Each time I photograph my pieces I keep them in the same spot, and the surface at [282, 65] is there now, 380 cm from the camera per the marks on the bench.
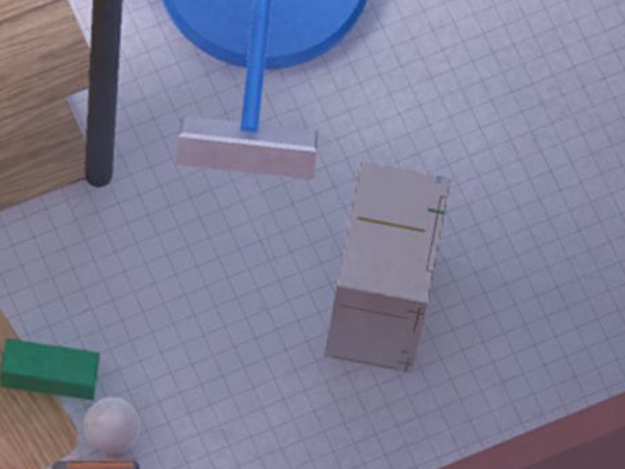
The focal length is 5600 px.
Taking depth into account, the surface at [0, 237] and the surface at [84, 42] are 20 cm apart.
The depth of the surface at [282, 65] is 380 cm.
